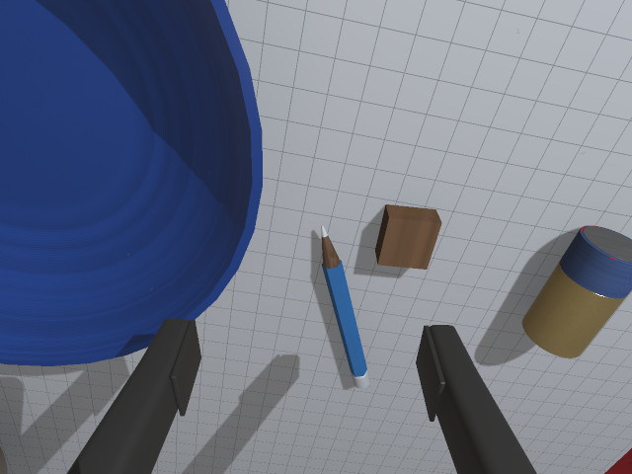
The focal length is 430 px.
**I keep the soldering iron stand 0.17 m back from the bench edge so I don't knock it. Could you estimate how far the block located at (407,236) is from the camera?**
About 0.165 m.

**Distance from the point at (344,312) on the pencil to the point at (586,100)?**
About 0.121 m.

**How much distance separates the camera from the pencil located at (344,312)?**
About 0.19 m.

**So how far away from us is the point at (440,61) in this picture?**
About 0.139 m.

